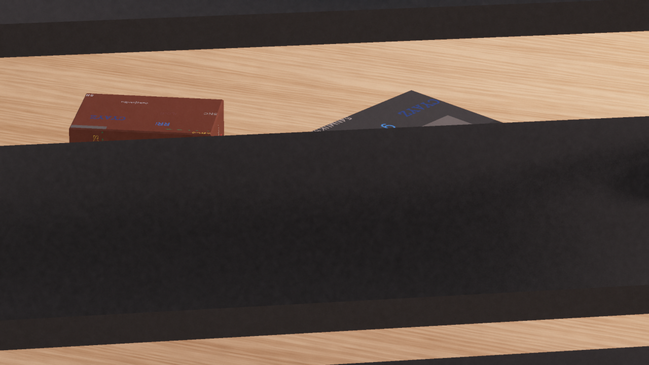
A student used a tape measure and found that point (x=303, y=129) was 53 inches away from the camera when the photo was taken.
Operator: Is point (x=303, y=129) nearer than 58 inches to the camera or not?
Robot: Yes
